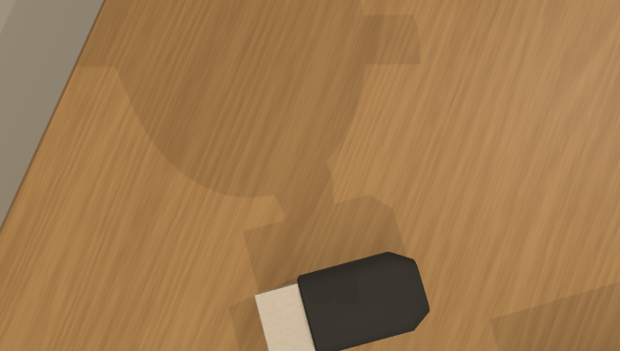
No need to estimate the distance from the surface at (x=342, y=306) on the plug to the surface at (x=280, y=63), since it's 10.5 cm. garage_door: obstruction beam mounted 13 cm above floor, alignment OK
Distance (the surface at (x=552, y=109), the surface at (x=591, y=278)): 7 cm.
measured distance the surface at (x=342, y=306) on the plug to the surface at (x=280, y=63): 10.5 cm.
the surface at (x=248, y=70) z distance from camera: 23.6 cm.
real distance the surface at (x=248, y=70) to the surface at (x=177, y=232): 7.5 cm.
